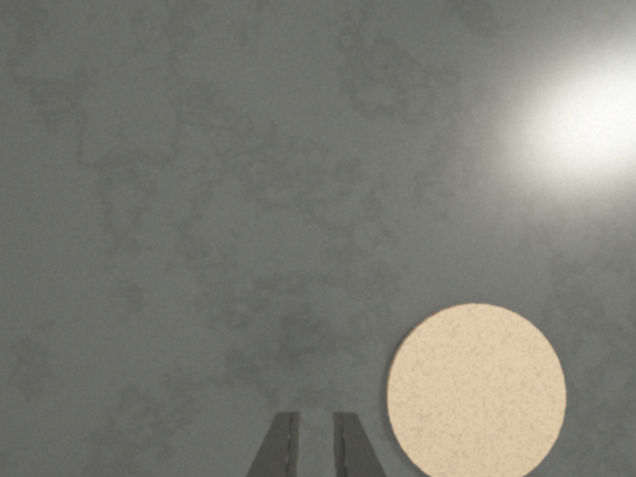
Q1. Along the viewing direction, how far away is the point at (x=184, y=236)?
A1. 24.3 cm

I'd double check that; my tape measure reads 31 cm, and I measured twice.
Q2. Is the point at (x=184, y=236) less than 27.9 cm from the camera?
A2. no

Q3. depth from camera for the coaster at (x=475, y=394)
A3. 31.2 cm

